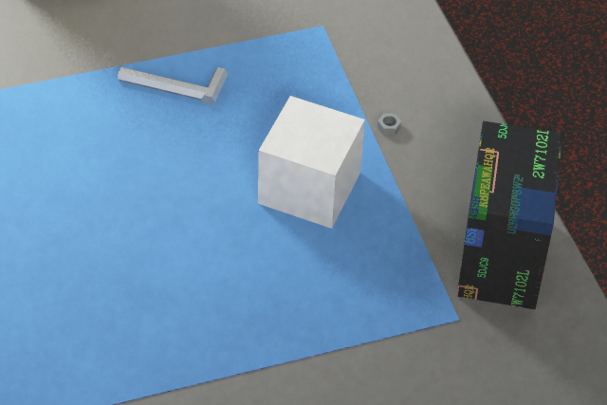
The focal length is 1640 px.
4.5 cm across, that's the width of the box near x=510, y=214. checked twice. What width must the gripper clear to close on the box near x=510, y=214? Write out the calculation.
Physical span ~ 4.5 cm, as given
There's nothing to calculate: the width is 4.5 cm.
